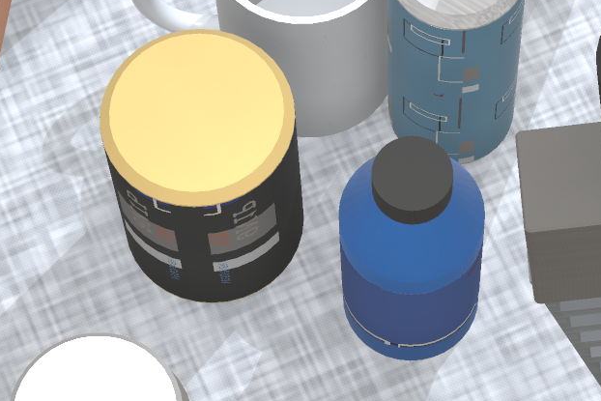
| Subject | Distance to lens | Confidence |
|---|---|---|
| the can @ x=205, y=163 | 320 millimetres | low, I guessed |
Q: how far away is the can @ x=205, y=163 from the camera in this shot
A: 968 millimetres
